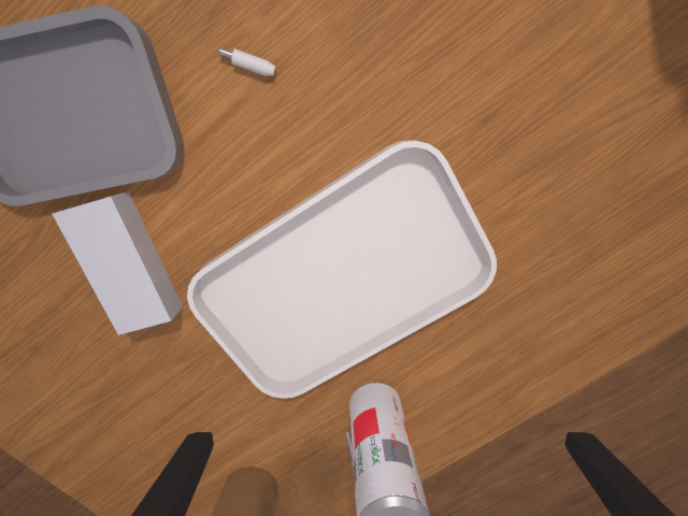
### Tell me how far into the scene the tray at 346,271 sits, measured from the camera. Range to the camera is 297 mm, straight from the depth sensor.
297 mm

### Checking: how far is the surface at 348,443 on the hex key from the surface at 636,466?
about 1200 mm

